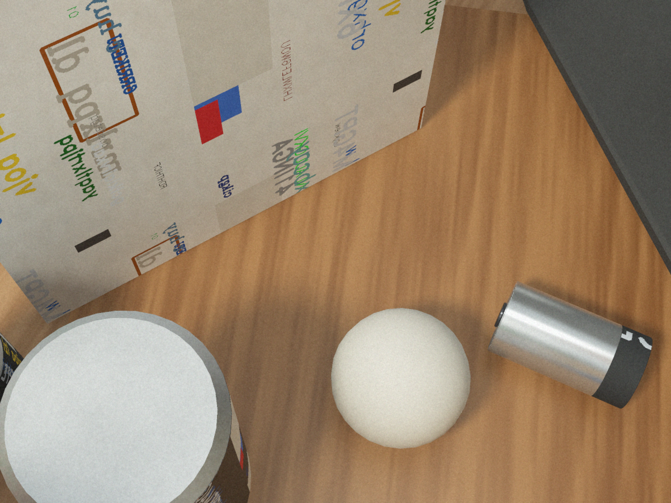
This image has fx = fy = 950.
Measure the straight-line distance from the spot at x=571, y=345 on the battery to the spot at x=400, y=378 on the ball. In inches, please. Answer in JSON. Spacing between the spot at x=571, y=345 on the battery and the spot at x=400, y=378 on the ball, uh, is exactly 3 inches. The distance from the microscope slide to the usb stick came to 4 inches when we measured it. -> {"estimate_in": 3}
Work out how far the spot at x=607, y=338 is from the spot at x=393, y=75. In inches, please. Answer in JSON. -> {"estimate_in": 5}
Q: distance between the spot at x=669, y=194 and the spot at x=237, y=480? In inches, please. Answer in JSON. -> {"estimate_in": 9}
